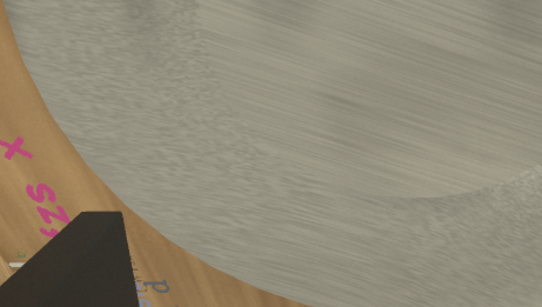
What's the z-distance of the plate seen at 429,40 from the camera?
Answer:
0.114 m.
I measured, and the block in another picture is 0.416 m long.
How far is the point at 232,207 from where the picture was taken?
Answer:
0.148 m.
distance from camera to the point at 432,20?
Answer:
0.111 m.
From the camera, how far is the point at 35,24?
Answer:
0.121 m.
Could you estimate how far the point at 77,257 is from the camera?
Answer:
0.075 m.
